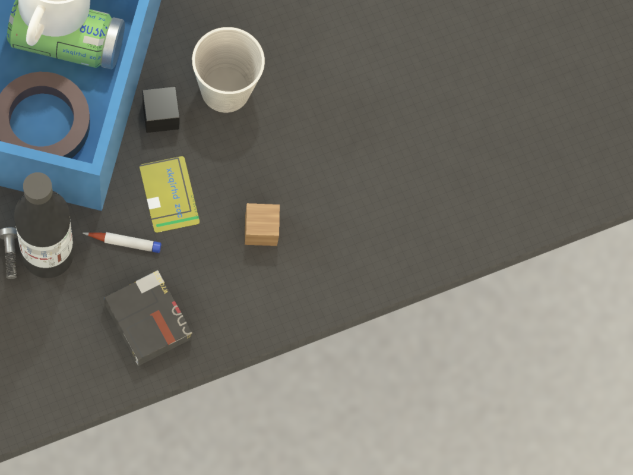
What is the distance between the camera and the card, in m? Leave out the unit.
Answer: 2.34
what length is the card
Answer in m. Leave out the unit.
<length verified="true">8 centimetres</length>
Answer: 0.08
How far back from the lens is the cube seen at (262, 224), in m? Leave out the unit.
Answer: 2.18
